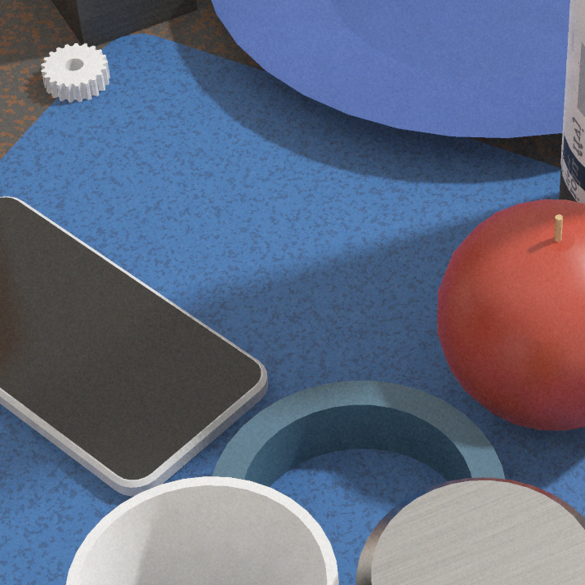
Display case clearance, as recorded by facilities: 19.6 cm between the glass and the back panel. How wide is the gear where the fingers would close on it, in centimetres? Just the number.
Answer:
2.7
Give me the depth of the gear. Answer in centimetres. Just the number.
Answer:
80.5
